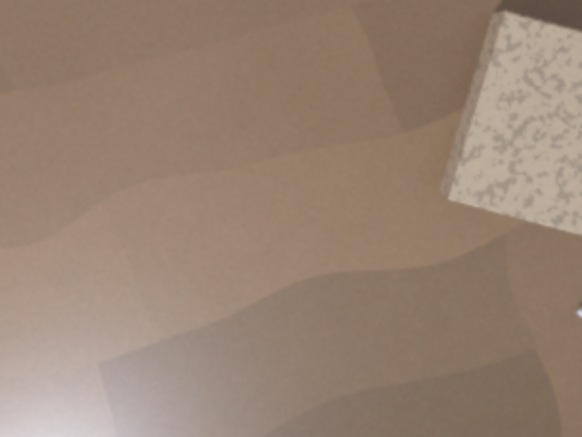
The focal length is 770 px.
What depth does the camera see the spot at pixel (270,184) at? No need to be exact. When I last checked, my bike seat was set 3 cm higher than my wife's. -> 32 cm
